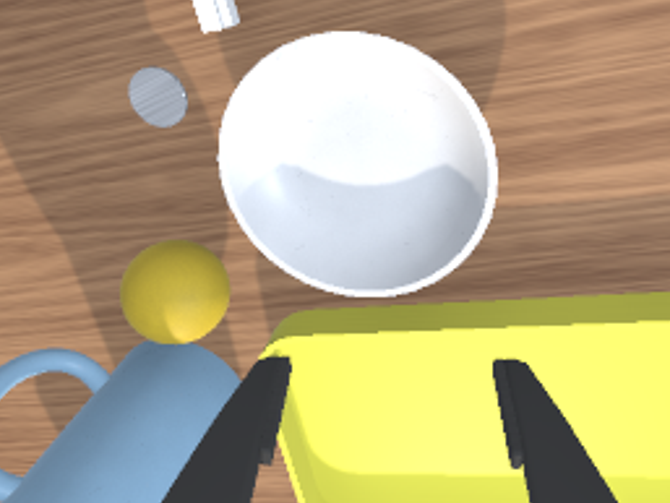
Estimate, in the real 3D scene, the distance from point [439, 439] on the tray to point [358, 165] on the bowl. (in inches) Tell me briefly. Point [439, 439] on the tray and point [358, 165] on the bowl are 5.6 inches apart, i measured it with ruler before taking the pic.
5.6 inches

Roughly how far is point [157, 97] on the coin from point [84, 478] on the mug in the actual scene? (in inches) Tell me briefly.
I get 5.7 inches.

